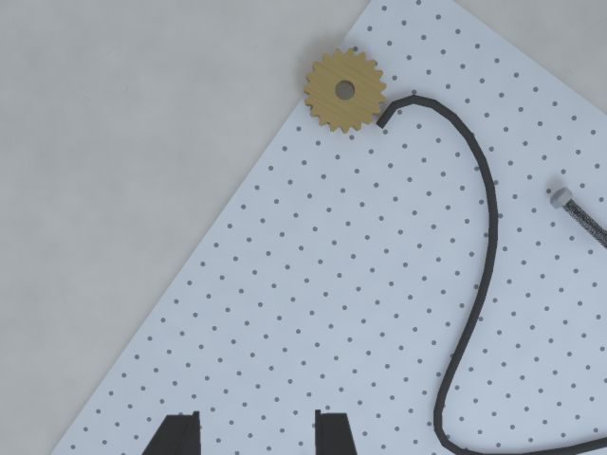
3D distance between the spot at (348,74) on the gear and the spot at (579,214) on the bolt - 16.8 cm
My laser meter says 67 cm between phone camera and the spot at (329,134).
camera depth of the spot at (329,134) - 67 cm
